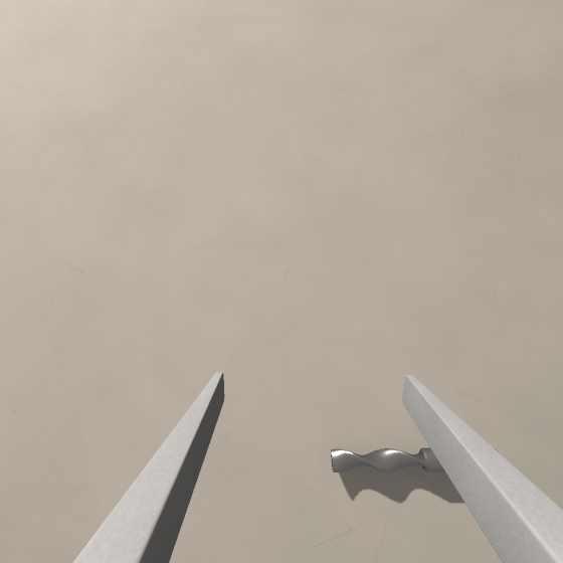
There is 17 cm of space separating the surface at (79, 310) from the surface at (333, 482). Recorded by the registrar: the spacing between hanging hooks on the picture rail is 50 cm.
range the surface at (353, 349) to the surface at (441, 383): 5 cm
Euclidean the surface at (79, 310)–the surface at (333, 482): 17 cm
